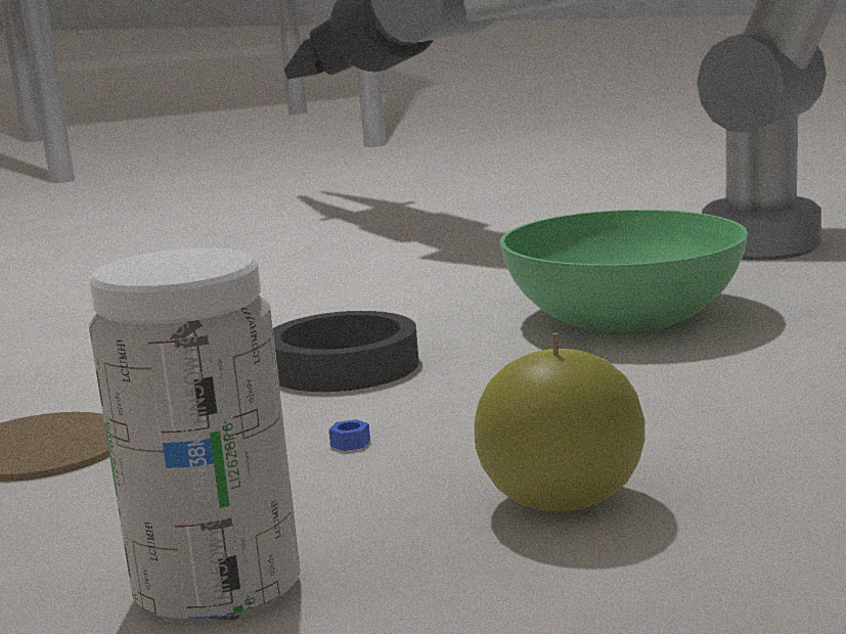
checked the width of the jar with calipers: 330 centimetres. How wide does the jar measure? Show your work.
330 centimetres can't be right, so I'll go by the picture.
Distance from the camera ≈ 55.9 cm
Edge pixels: (108, 446), (283, 426)
Apparent span = √((283 − 108)² + (446 − 426)²) = 176 px
Focal length ≈ 1390 px
Physical span = distance from the camera × apparent span ÷ focal length = 55.9 × 176 ÷ 1390 = 7.1 cm
